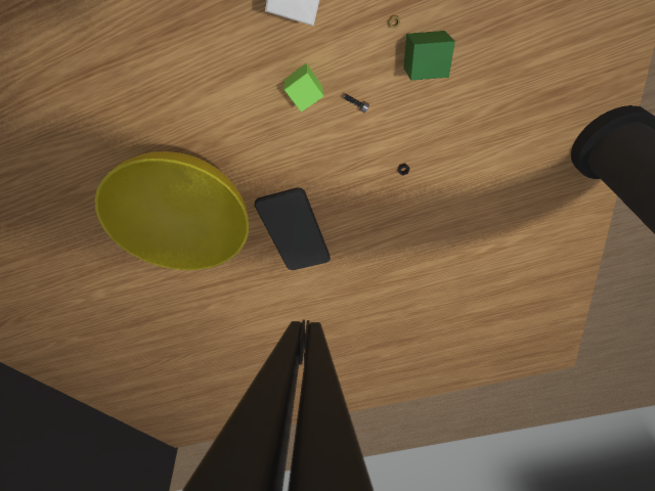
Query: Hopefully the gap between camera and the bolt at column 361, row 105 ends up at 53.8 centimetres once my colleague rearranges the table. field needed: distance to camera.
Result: The scene depth at the bolt at column 361, row 105 is 40.6 centimetres.
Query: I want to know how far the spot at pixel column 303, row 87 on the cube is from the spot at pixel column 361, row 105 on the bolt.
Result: A string stretched from the spot at pixel column 303, row 87 on the cube to the spot at pixel column 361, row 105 on the bolt would measure 7.1 centimetres.
